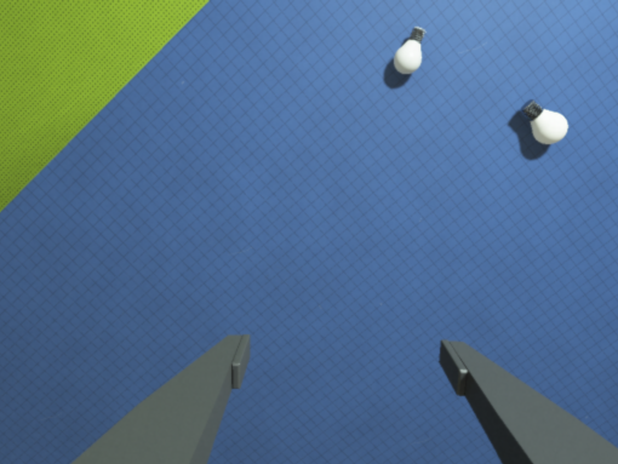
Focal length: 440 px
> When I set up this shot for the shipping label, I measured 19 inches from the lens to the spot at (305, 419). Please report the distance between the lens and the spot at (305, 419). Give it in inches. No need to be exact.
19 inches
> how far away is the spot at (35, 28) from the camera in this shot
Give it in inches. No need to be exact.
Approx. 50 inches
